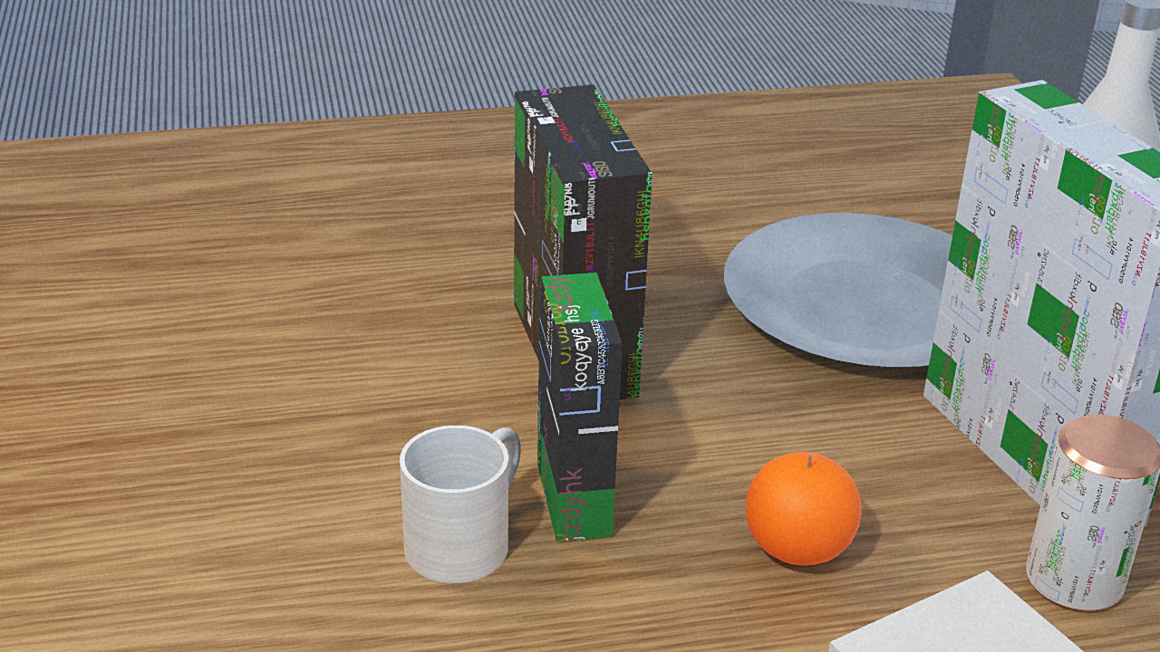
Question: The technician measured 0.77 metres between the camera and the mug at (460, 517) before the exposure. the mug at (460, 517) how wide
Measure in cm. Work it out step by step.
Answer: Depth ~ 77.0 cm (from the question)
Edge pixels: (401, 504), (507, 504)
Span in pixels = 507 - 401 = 106 px
Focal length ~ 1560 px
Physical span = depth * span in pixels / focal length = 77.0 * 106 / 1560 = 5.2 cm
